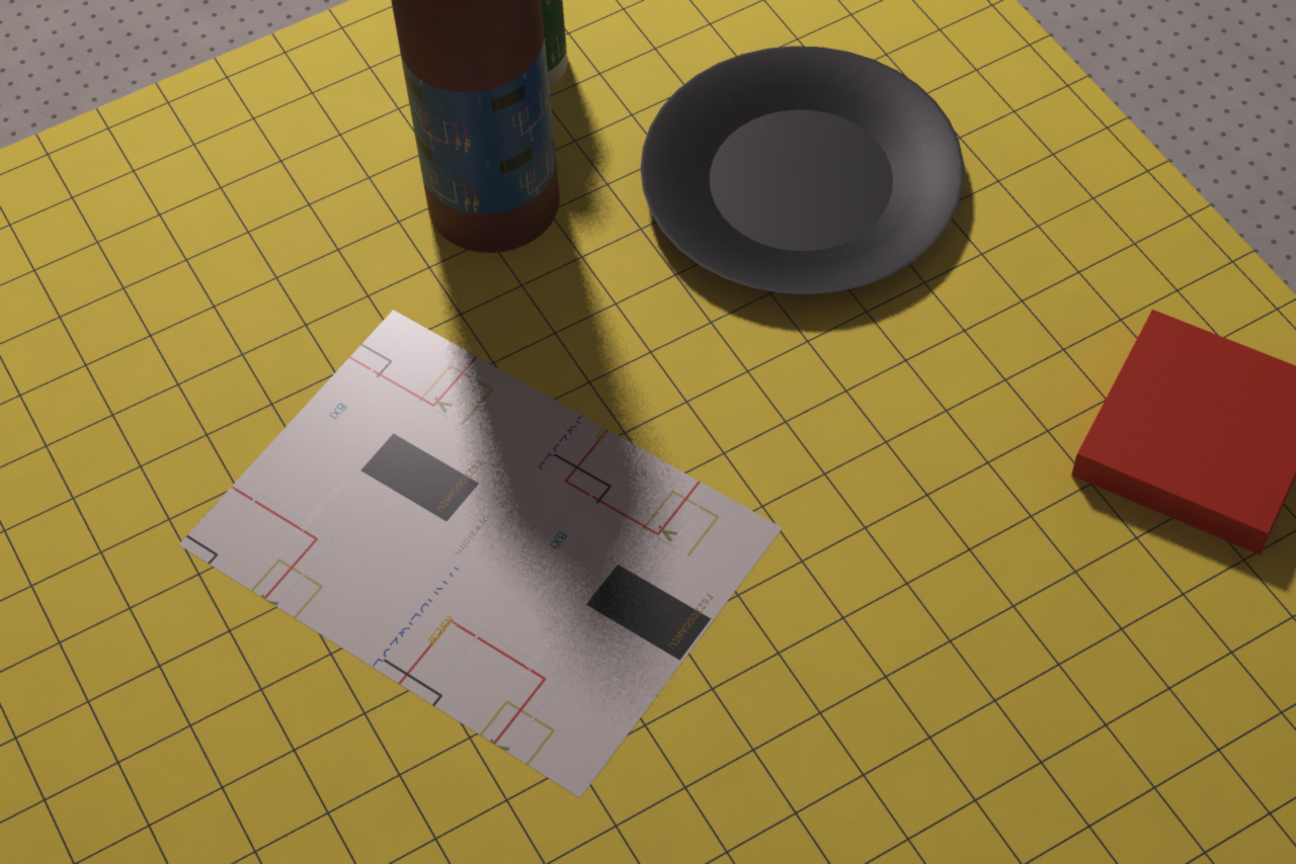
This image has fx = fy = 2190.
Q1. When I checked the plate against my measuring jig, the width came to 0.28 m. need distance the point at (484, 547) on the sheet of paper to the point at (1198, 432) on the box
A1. A string stretched from the point at (484, 547) on the sheet of paper to the point at (1198, 432) on the box would measure 0.57 m.

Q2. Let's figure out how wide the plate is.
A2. The physical width of the plate comes out to 0.28 m.

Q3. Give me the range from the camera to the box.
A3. Seen from the camera, the box lies at a depth of 1.73 m.

